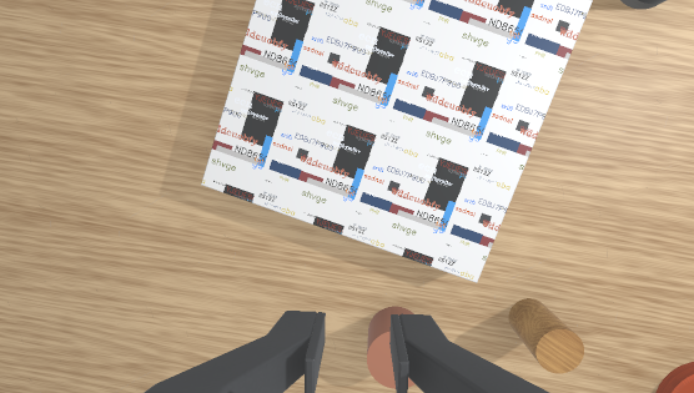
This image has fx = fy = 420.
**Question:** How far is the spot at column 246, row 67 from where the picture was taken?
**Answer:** 0.362 m

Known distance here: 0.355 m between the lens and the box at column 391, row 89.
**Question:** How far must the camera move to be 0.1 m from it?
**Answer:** 0.255 m

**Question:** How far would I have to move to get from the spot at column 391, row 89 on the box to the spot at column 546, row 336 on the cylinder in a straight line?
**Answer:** 0.245 m

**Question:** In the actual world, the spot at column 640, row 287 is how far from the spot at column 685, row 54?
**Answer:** 0.225 m

